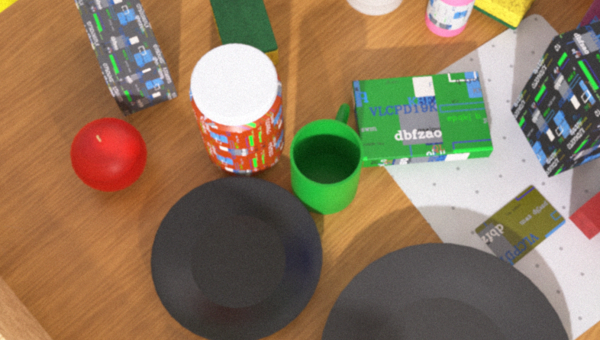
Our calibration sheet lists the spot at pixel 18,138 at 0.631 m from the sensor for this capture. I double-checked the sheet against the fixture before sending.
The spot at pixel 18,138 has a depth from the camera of 0.631 m.
